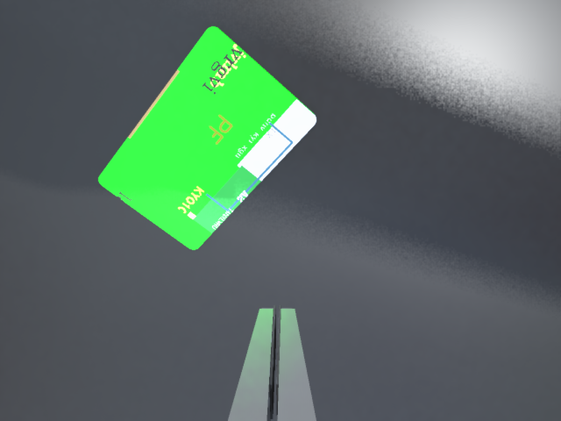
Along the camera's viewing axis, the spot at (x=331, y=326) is 23.1 centimeters out.
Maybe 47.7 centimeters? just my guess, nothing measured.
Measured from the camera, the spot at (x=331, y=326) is 23.1 centimeters away.
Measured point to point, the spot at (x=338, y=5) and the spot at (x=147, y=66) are 7.6 centimeters apart.
